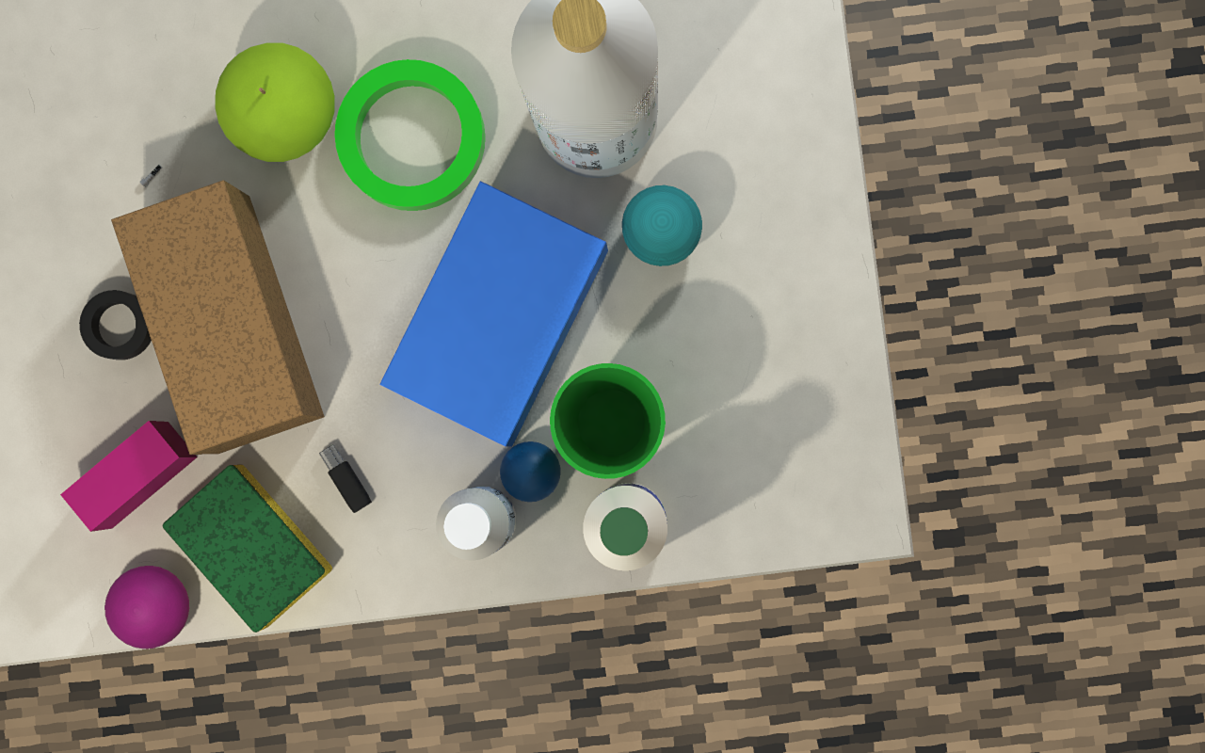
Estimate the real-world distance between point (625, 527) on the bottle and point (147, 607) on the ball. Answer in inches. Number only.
14
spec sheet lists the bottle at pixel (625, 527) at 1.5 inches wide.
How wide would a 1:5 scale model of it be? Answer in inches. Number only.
0.3
